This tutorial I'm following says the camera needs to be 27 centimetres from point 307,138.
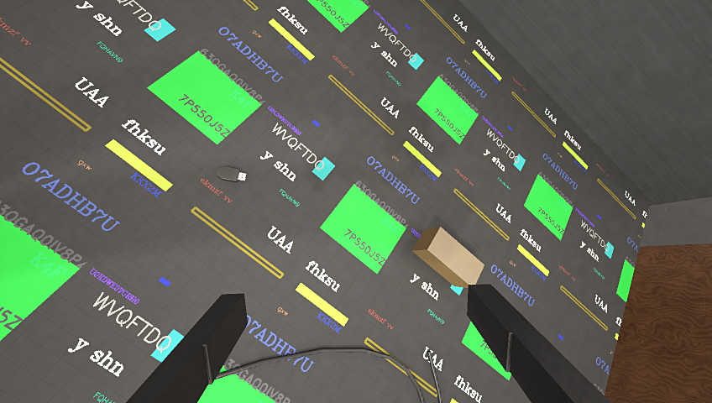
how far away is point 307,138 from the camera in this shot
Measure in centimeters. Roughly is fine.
Approx. 33 centimetres
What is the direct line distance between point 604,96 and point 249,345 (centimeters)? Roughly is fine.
Approx. 62 centimetres
